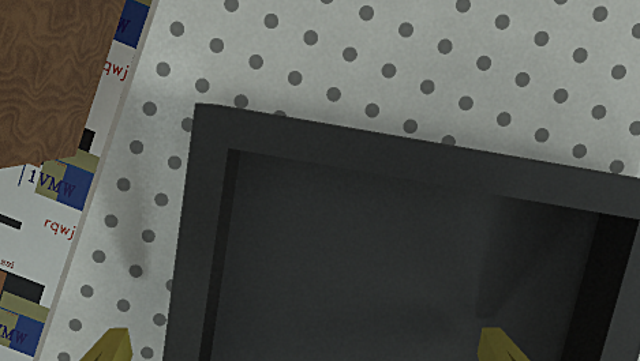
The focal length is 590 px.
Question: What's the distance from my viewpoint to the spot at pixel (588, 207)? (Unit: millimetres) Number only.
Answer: 104

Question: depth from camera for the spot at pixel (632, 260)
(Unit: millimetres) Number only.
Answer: 105

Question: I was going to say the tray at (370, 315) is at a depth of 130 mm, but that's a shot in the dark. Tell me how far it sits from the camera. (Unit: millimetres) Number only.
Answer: 123

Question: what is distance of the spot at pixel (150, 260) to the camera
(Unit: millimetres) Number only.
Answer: 126

